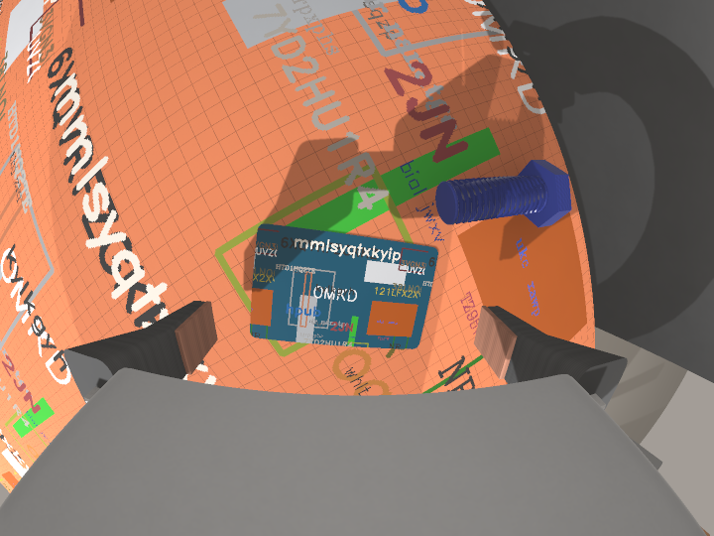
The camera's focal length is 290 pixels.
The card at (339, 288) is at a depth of 131 millimeters.
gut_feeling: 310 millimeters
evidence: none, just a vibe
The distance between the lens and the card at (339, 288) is 131 millimeters.
